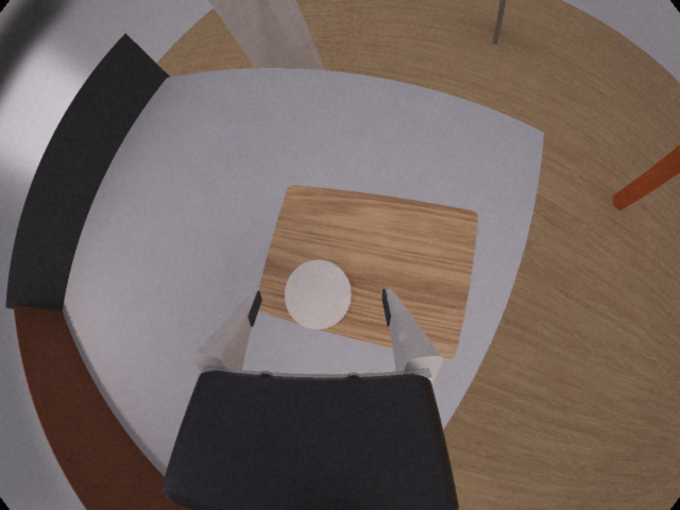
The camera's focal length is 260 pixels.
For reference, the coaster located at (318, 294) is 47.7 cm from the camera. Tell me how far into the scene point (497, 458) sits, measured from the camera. Point (497, 458) has a depth from the camera of 111.1 cm.
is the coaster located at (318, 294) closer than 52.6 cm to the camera Yep.
